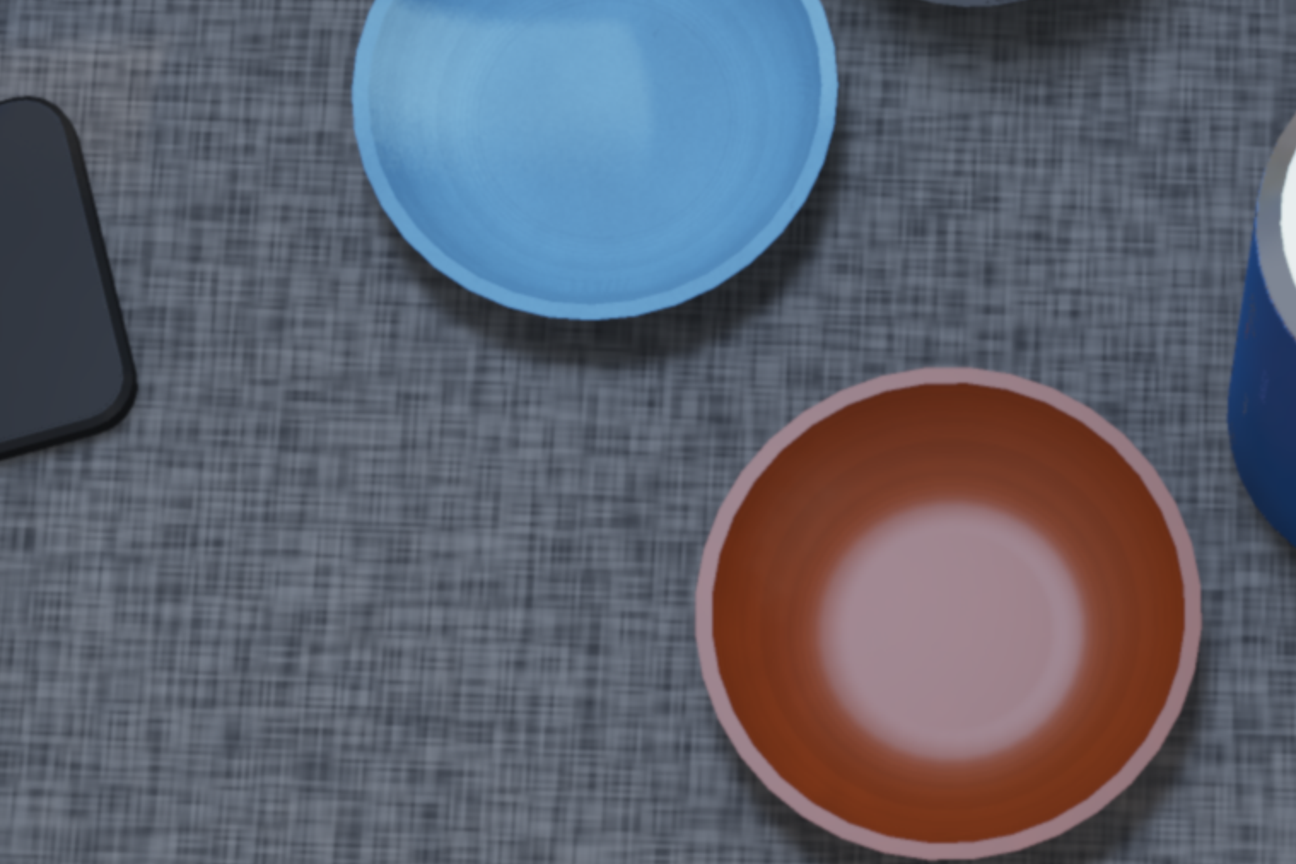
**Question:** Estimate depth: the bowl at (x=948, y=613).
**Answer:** It's roughly 76 centimetres from the lens.

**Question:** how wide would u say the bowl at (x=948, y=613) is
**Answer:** Just about 9 centimetres.

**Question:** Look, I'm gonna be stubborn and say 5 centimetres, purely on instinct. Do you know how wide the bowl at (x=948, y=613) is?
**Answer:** 9 centimetres

